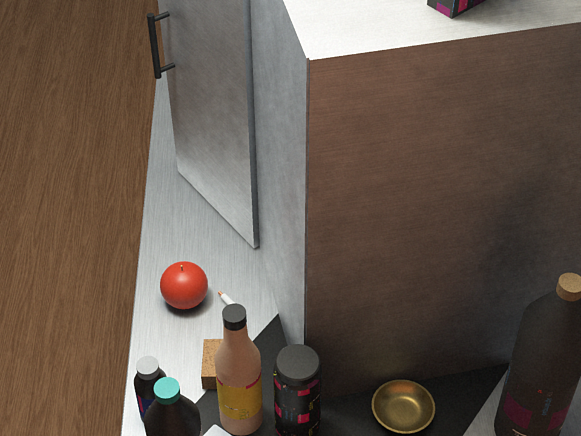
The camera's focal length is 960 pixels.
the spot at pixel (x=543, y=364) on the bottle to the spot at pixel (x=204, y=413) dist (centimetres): 48
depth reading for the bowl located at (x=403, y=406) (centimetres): 135
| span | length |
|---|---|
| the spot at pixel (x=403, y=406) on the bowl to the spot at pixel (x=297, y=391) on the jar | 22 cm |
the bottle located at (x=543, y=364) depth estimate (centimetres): 125
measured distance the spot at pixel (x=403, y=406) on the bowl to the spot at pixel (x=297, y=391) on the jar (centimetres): 22
